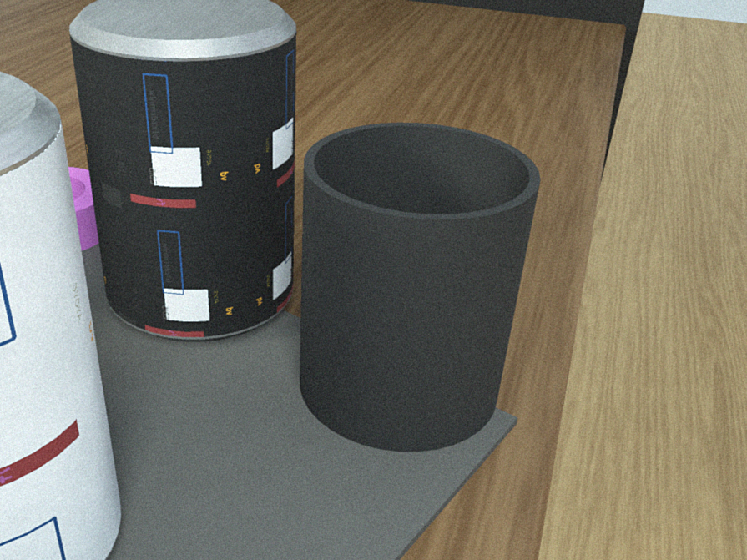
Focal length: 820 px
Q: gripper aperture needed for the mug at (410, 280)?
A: My estimate is 0.065m.
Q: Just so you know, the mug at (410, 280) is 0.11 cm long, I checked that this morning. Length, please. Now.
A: Roughly 0.106m. The 0.11 cm figure must have the wrong number or unit.
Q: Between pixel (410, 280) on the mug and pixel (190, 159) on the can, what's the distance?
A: ~0.085m
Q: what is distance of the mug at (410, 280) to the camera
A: It's 0.223m away.
